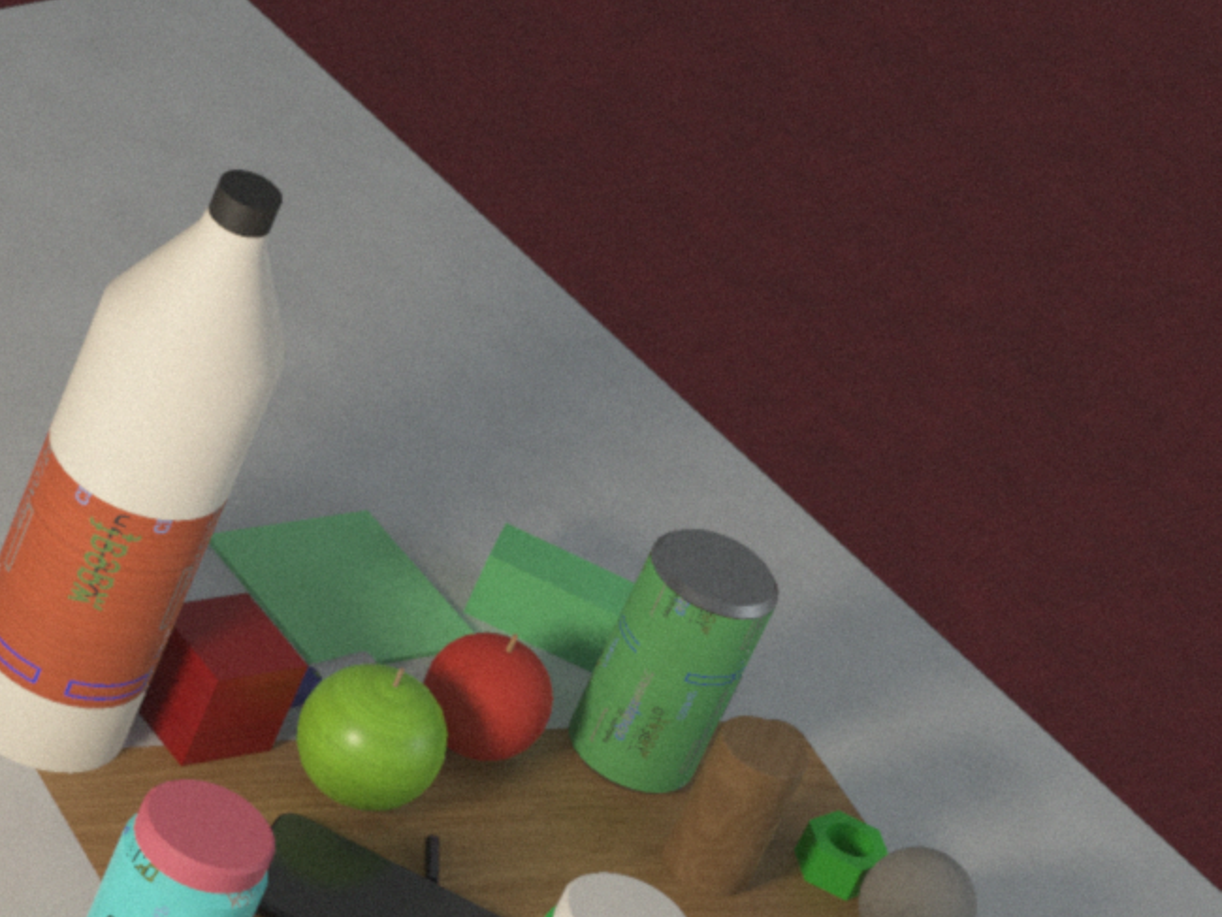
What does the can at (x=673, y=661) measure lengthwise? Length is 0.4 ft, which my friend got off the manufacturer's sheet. 0.4 ft
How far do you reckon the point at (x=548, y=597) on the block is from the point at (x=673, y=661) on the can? 0.4 ft
